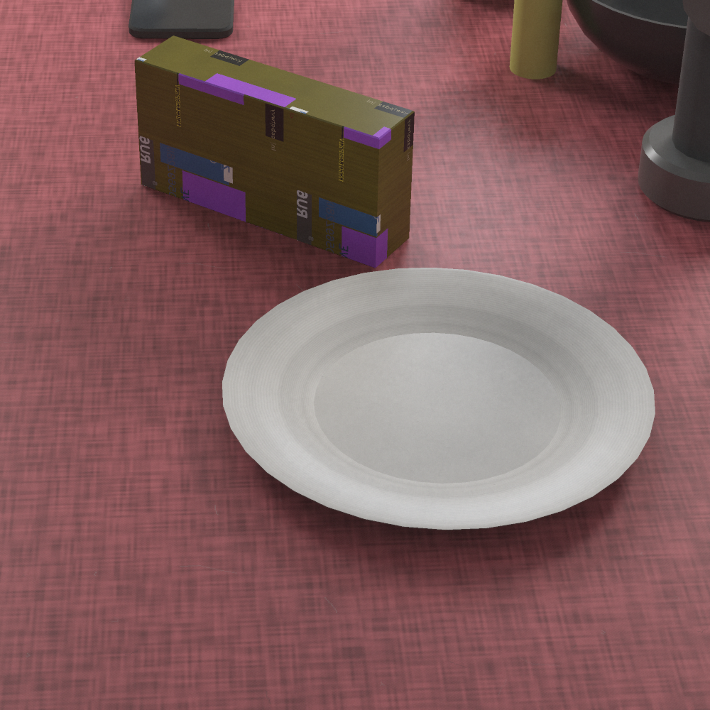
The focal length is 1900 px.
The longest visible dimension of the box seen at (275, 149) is 19 cm.
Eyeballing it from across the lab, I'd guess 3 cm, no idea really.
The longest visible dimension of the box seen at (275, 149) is 19 cm.
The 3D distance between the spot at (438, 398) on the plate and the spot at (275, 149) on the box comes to 21 cm.
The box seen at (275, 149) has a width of 10 cm.
